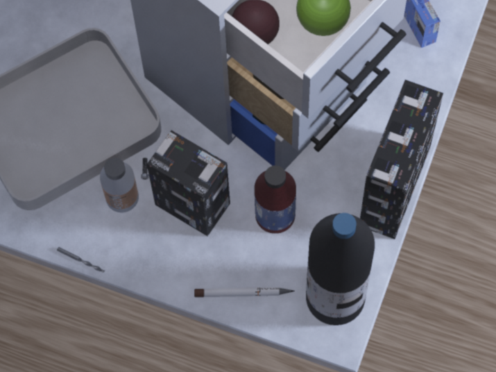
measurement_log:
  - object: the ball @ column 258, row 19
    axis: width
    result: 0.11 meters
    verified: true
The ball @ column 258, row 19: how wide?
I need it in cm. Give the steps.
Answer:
True size = 11.0 cm (given)
Answer: 11.0 cm
